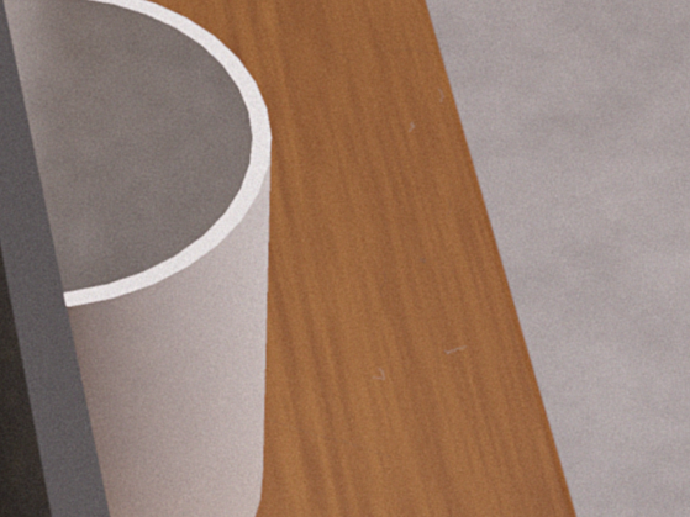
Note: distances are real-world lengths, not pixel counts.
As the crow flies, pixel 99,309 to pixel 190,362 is 3 cm.
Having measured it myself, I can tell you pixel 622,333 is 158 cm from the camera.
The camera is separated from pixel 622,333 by 158 cm.
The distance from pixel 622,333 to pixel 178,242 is 104 cm.
